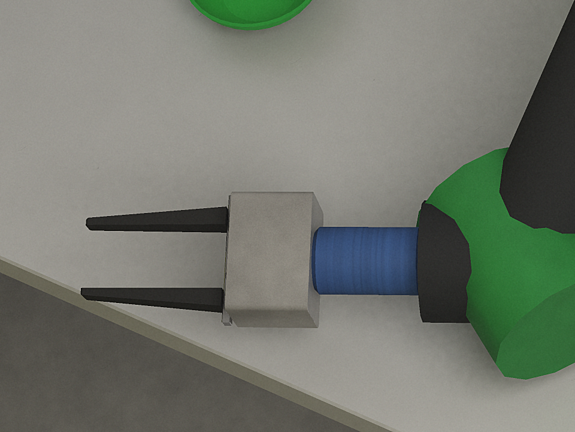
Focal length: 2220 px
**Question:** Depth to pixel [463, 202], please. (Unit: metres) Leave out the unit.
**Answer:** 1.5

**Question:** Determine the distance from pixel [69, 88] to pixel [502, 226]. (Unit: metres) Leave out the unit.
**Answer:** 0.43

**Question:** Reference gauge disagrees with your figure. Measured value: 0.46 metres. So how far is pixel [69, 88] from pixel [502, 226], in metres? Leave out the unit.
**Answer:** 0.46

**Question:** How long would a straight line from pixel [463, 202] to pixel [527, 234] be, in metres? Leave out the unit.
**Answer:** 0.06

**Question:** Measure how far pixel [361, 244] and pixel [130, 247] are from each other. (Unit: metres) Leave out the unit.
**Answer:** 0.24

